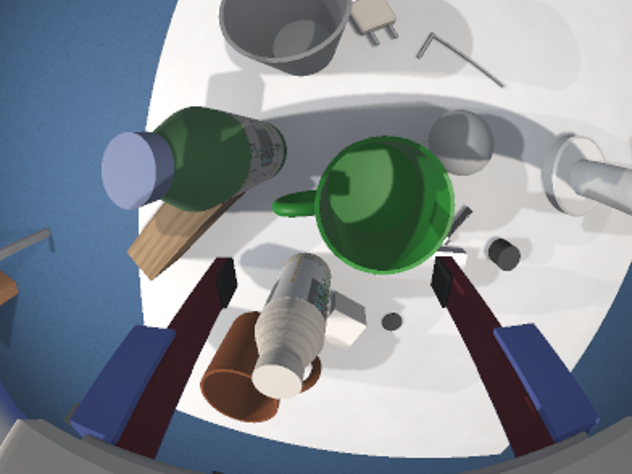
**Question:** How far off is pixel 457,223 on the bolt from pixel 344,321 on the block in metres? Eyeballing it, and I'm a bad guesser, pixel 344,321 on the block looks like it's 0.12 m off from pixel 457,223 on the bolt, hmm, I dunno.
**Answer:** 0.143 meters

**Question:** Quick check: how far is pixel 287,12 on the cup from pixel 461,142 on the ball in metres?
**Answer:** 0.181 meters

